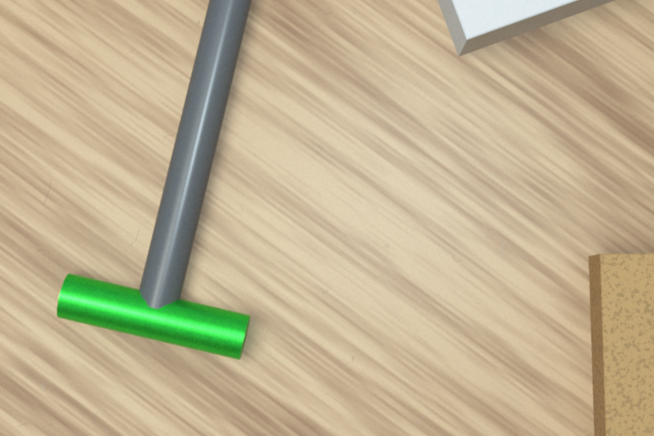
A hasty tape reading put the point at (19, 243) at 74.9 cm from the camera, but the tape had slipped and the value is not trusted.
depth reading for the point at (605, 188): 86.3 cm
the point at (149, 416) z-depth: 85.5 cm
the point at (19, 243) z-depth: 86.2 cm
